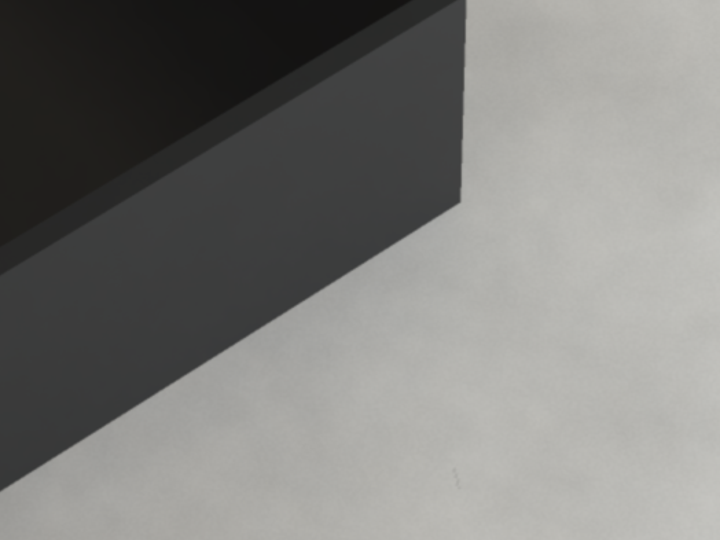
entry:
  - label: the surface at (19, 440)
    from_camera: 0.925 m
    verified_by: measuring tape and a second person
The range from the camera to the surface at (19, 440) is 0.925 m.
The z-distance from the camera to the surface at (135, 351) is 0.933 m.
